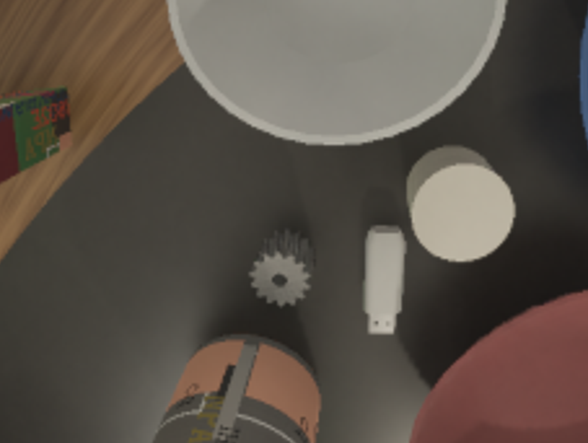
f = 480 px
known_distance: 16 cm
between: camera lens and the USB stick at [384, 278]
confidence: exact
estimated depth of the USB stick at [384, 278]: 16 cm
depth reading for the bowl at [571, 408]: 18 cm
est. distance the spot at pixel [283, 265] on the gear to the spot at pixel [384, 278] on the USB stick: 4 cm
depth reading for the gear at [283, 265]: 15 cm
